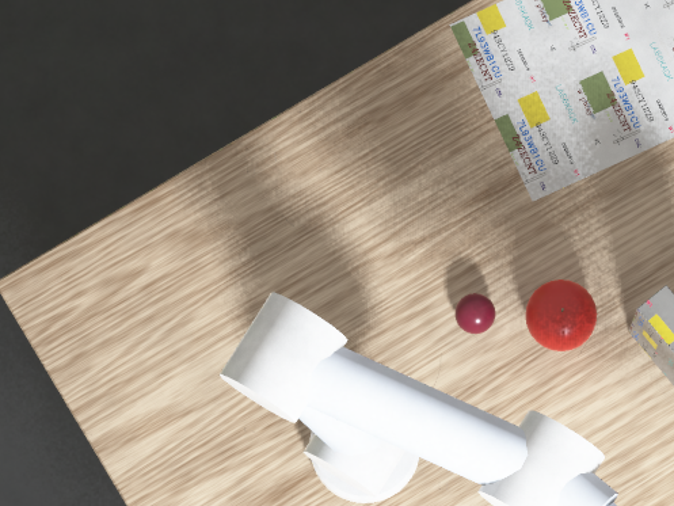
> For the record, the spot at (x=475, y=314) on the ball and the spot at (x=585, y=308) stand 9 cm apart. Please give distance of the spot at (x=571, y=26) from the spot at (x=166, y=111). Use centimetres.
71 cm
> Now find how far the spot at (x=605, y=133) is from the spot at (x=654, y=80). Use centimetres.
Straight line: 6 cm.
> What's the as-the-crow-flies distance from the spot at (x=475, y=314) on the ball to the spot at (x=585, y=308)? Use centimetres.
I get 9 cm.
